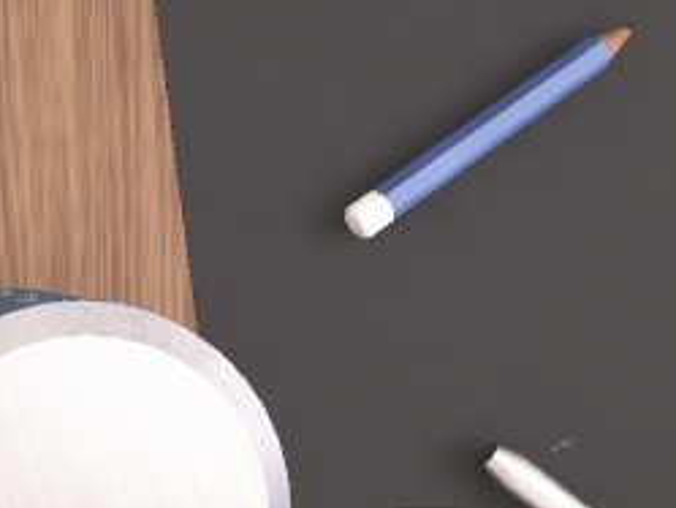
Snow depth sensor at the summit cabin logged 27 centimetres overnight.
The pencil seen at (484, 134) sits 28.5 centimetres from the camera.
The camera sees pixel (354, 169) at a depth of 28.1 centimetres.
